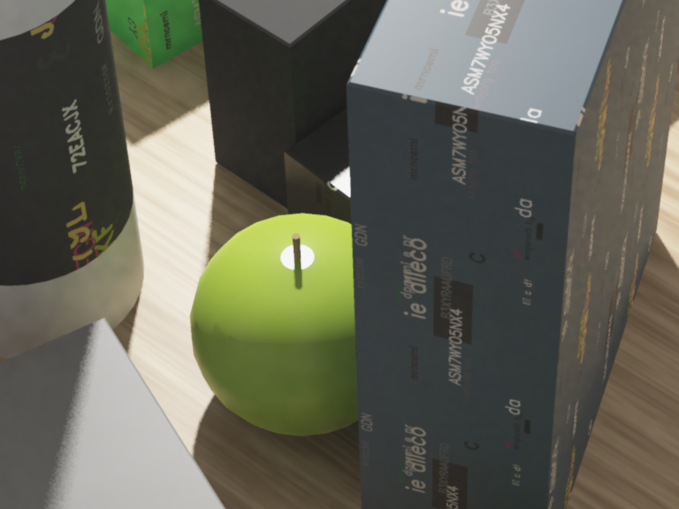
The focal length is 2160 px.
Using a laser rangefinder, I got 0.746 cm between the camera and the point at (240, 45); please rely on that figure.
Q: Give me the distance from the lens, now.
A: That 0.746 cm doesn't fit this picture. I'd estimate 0.746 meters.
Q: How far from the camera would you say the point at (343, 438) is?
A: Its depth is about 0.724 meters.
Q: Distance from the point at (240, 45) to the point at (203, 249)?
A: Somewhere around 0.08 meters.
